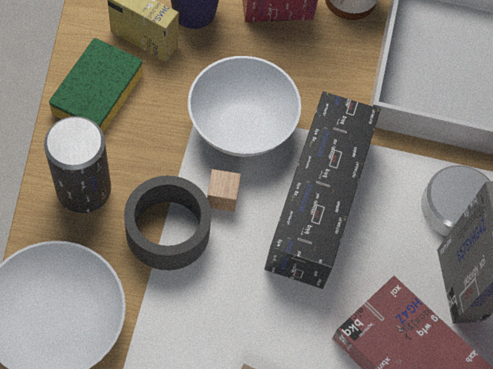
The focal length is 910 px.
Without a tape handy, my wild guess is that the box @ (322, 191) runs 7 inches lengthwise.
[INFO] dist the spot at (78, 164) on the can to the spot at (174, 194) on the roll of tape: 6 inches
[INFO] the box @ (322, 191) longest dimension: 9 inches
